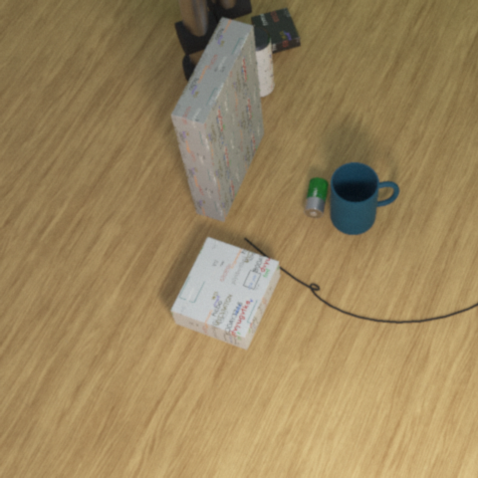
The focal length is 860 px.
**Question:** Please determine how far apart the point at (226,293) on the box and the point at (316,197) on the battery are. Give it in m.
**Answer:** Somewhere around 0.23 m.

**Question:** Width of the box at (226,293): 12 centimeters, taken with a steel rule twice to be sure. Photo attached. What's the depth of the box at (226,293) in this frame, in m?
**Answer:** The depth is 1.23 m.

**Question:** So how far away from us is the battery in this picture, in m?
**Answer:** Depth: 1.32 m.

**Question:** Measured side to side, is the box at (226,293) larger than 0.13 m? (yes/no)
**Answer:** No

